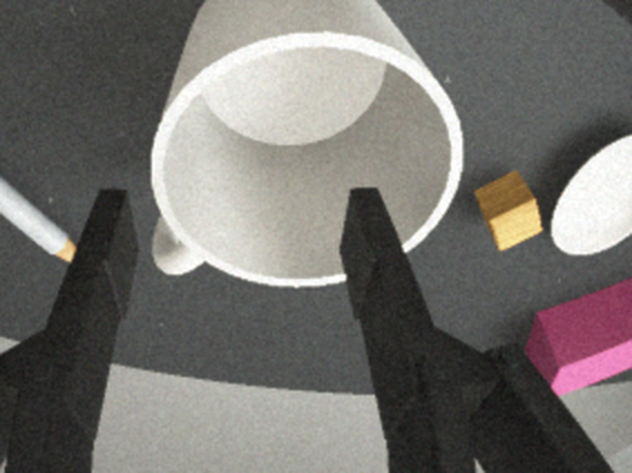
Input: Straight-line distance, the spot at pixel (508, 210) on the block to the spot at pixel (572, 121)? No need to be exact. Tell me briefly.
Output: My estimate is 2 inches.
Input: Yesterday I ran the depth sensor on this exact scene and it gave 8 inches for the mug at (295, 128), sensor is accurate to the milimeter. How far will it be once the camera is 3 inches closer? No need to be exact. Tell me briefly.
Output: That would be 5 inches.
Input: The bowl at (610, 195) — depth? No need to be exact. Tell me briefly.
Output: It's 10 inches away.
